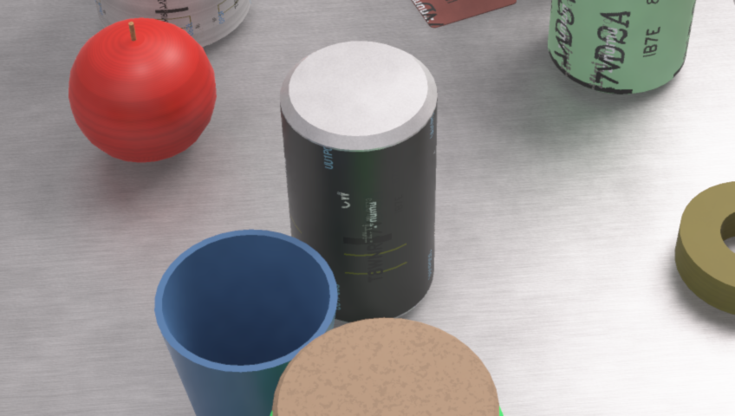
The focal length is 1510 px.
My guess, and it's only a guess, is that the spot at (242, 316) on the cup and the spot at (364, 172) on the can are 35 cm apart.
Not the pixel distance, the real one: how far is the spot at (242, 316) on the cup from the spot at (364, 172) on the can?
9 cm
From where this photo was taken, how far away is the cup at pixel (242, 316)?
65 cm
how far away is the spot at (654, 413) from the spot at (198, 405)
20 cm
